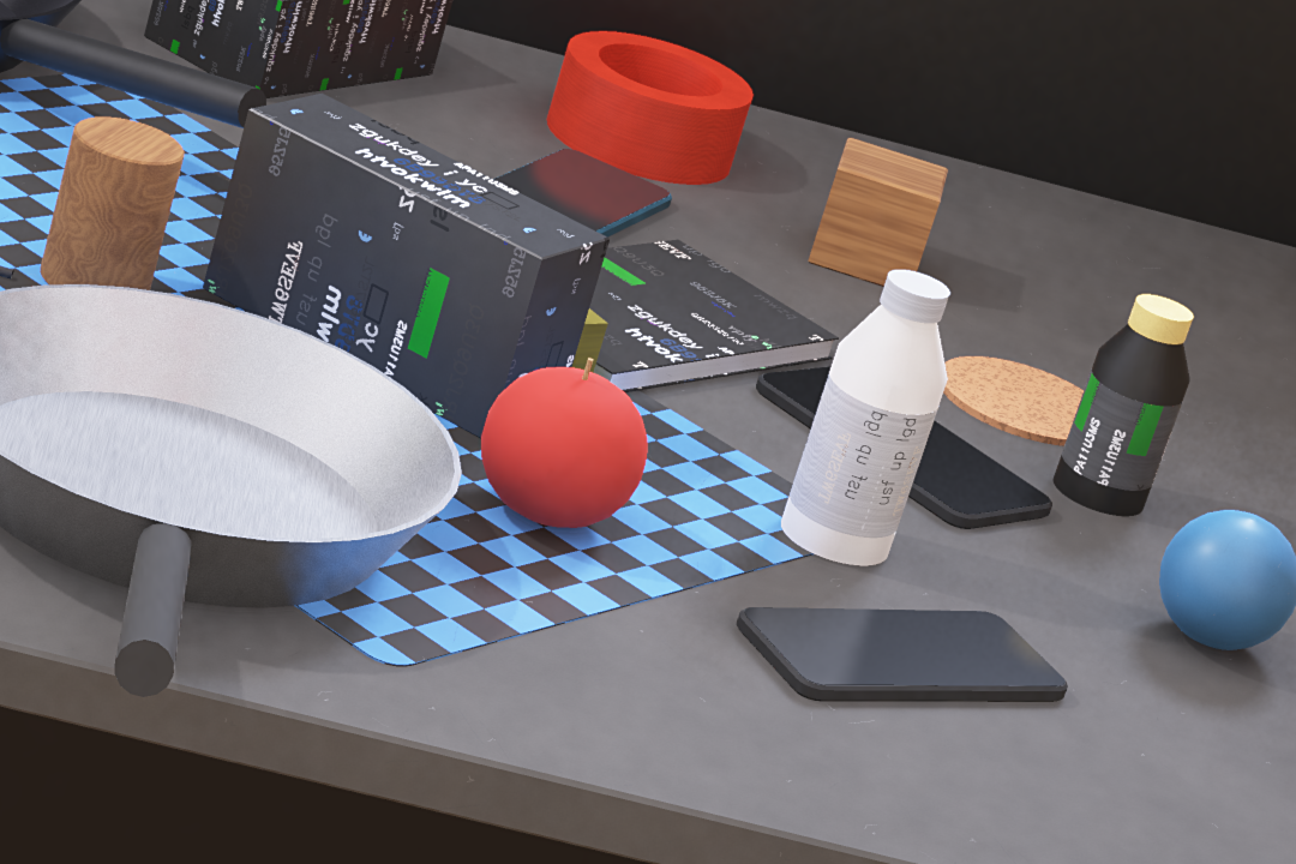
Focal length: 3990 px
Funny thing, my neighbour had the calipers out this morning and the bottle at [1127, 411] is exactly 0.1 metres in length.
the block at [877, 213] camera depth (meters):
2
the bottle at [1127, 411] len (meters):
0.1
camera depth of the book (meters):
1.8
